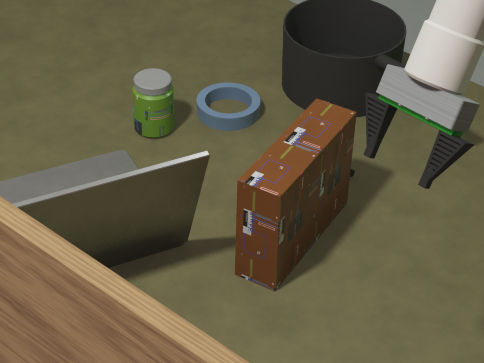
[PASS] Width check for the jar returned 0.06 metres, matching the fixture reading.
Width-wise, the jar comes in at 0.06 metres.
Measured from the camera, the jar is 1.67 metres away.
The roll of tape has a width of 0.1 metres.
